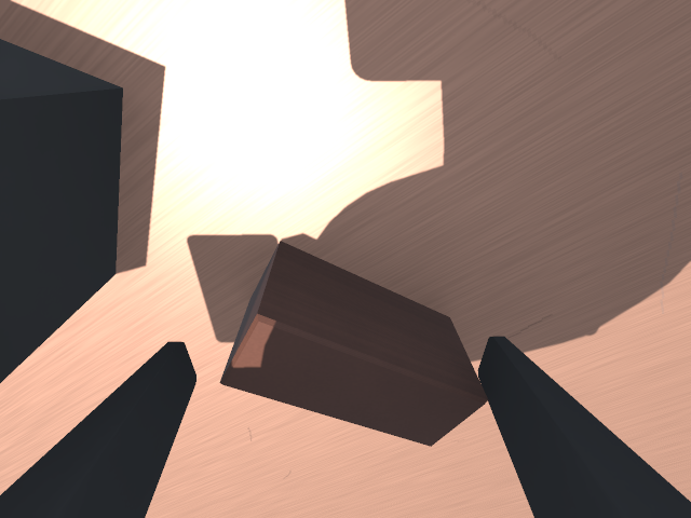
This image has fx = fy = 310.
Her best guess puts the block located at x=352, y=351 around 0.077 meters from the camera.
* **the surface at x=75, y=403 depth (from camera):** 0.133 meters
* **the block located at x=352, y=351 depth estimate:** 0.072 meters
